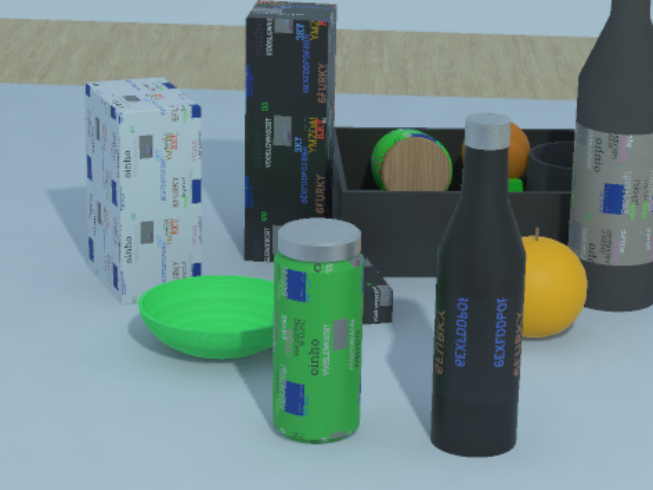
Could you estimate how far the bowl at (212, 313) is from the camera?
1.64 metres

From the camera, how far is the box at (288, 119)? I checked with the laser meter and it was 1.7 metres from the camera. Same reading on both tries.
1.7 metres

